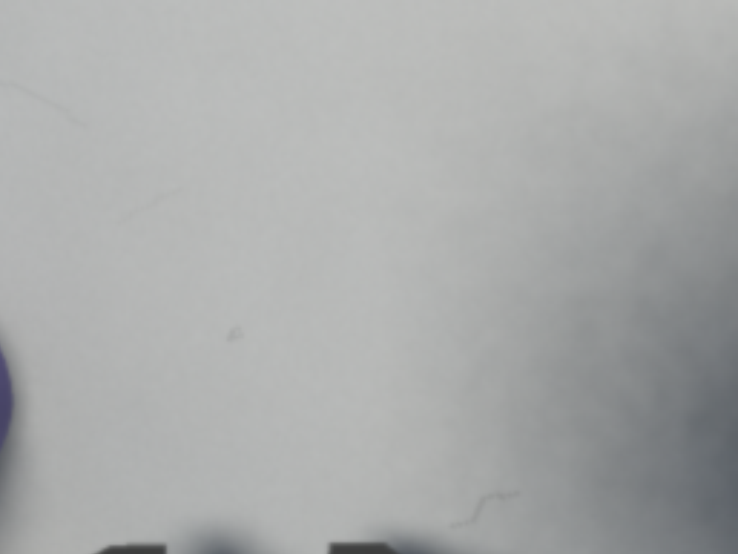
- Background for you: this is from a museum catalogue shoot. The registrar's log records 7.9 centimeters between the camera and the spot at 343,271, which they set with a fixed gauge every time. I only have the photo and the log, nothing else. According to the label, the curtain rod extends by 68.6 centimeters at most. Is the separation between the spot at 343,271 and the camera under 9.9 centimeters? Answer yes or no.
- Yes.
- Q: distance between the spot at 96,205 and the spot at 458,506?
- Approximately 3.3 centimeters.
